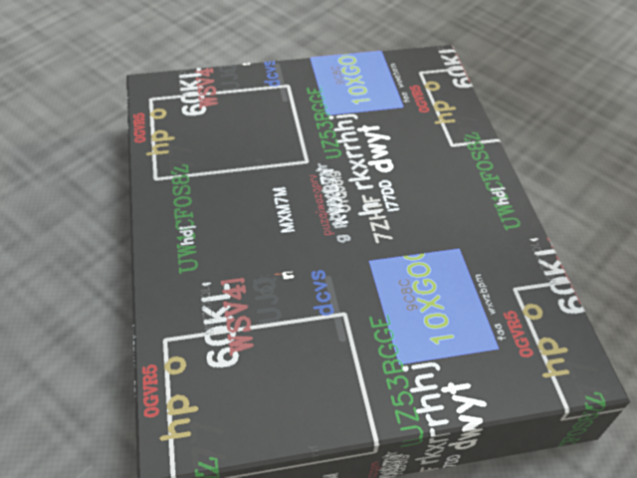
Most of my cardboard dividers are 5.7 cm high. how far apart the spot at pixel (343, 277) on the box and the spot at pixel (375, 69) 8.9 cm
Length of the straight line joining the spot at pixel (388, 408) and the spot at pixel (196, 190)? 8.5 cm
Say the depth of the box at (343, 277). 18.5 cm
